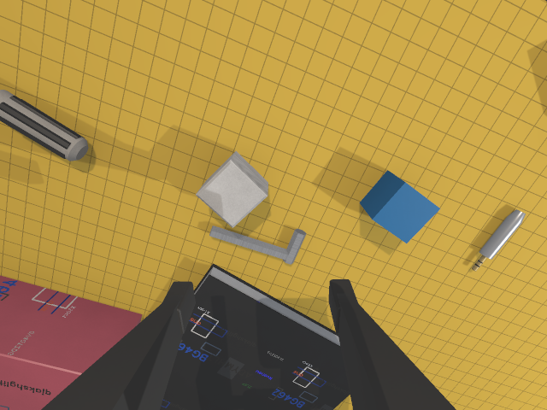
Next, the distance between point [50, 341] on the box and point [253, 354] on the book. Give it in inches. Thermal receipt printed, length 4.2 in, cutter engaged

5.7 in

